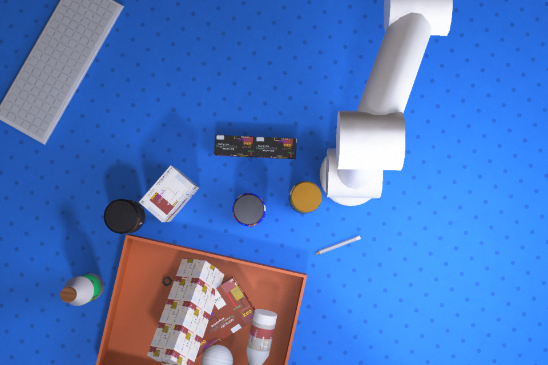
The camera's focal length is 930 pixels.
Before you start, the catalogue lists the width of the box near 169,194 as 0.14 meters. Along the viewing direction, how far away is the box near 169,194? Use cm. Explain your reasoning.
Real size = 14.0 cm (your figure)
Edges: (152, 214), (185, 175)
Size in the image = √((185 − 152)² + (214 − 175)²) = 51 px
Depth = focal length × real size ÷ size in the image = 930 × 14.0 ÷ 51 = 255.3 cm
